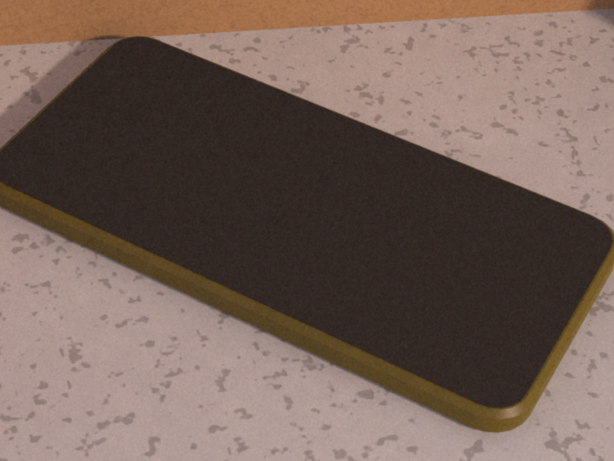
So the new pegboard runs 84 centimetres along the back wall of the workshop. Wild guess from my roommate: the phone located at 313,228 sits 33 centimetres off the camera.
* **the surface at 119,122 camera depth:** 38.8 centimetres
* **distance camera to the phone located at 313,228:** 36.5 centimetres
